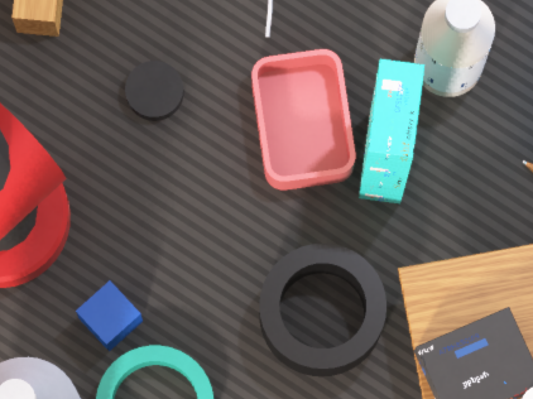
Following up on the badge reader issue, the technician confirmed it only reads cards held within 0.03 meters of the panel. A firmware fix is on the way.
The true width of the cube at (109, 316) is 0.04 meters.
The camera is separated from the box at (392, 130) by 2.01 meters.
